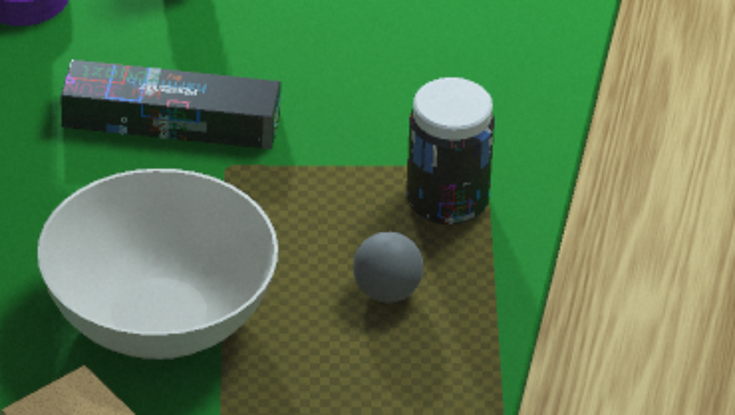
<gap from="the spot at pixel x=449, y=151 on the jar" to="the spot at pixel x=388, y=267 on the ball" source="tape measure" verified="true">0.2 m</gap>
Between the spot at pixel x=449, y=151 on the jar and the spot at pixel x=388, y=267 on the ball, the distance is 0.2 m.
